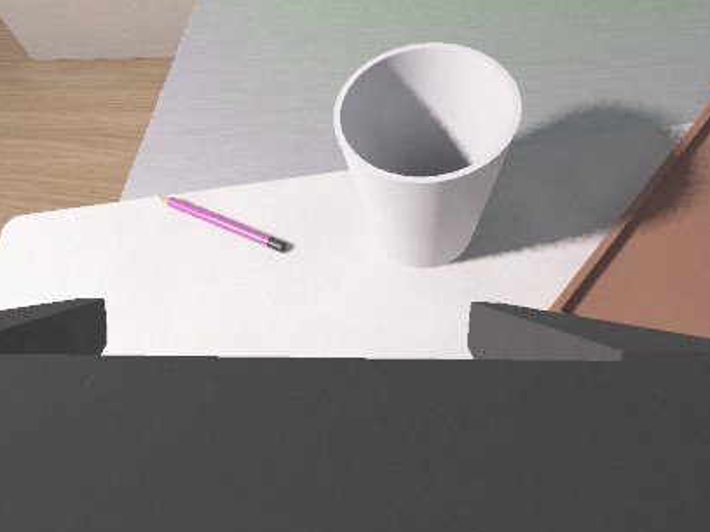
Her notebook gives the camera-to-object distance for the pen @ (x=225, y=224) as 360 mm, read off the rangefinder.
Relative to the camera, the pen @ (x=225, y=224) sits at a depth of 360 mm.
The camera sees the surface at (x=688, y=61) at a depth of 391 mm.
